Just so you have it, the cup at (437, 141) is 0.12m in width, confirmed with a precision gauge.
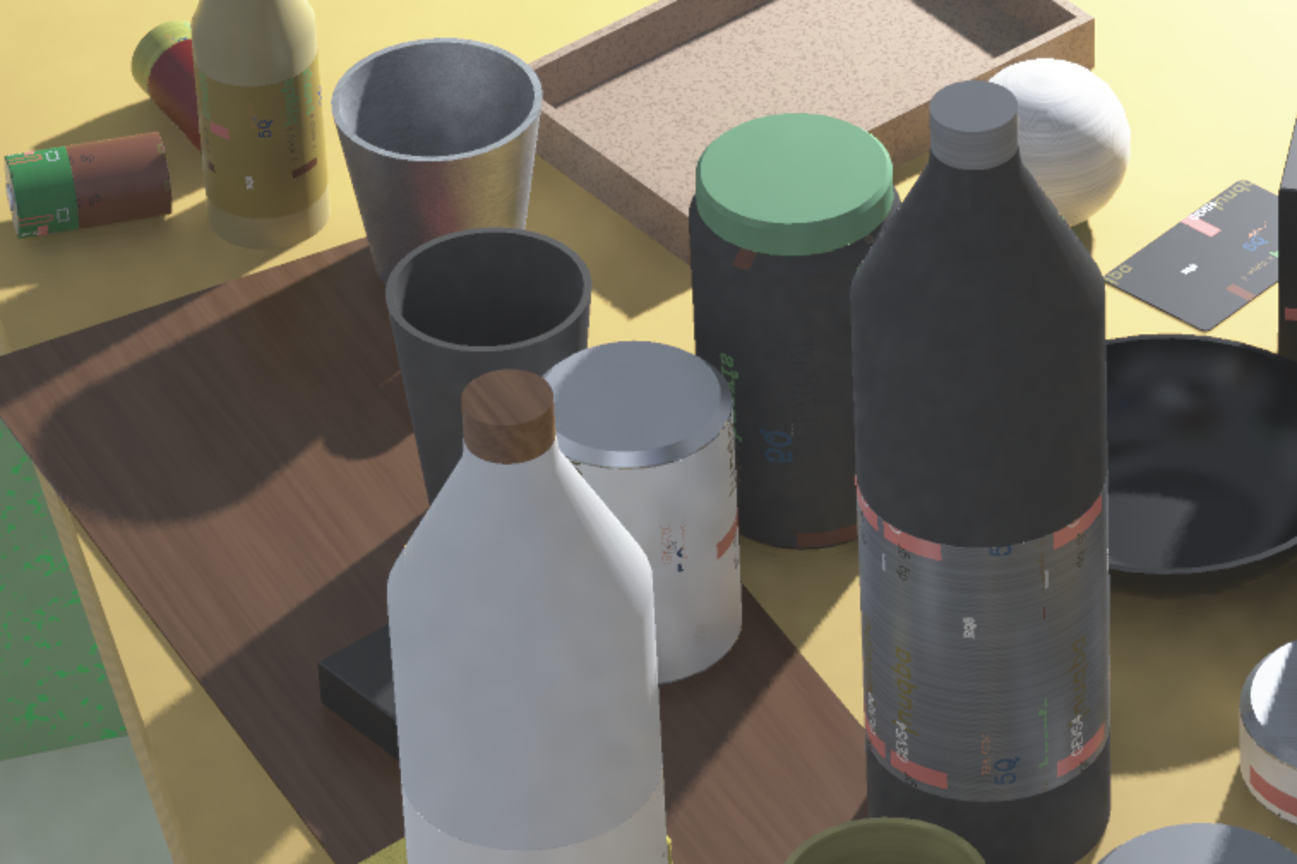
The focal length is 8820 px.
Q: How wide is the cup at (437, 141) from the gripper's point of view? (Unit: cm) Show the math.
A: Physical size ~ 12.0 cm (as stated)
So the width is 12.0 cm.
